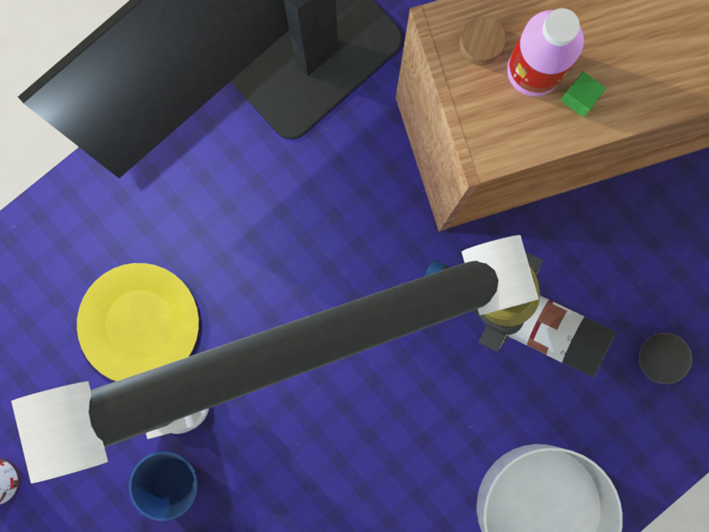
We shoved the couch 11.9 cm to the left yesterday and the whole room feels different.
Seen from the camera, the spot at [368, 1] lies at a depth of 143.4 cm.
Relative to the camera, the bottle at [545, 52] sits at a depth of 95 cm.
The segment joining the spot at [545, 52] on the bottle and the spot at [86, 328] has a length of 73.9 cm.
